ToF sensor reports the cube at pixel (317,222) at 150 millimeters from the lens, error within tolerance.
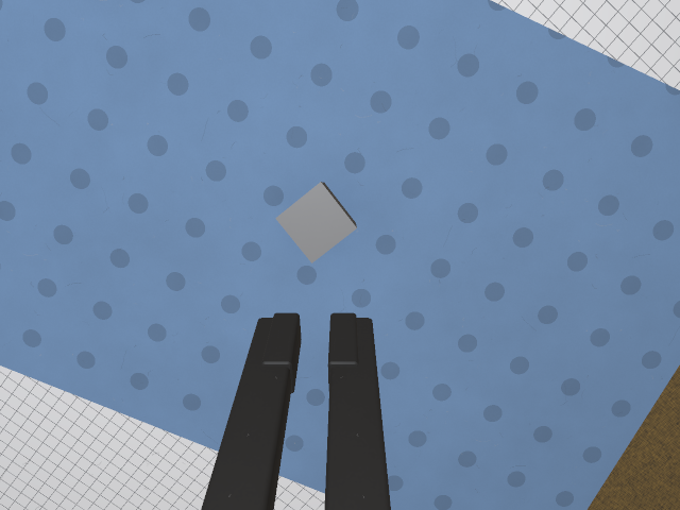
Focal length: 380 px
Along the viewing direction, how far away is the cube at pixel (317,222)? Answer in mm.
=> 150 millimeters from the camera.
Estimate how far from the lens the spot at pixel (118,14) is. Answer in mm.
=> 159 millimeters.
